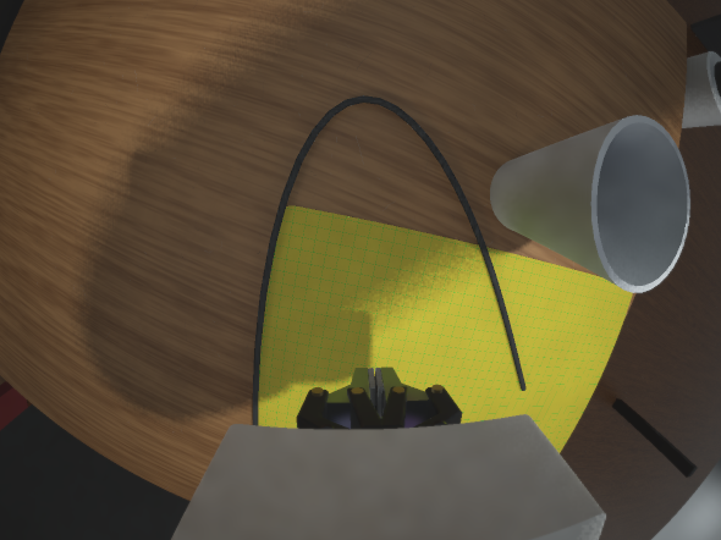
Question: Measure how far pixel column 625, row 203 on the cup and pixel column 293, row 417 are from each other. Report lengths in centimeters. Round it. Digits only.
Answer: 27

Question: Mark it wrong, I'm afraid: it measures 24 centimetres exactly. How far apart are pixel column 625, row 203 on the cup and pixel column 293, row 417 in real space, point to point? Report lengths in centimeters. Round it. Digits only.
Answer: 24

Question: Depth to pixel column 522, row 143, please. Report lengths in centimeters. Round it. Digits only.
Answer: 18

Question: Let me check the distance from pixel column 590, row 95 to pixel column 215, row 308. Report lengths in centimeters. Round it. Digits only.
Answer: 29

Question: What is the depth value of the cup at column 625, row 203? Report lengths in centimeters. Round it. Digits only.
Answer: 12

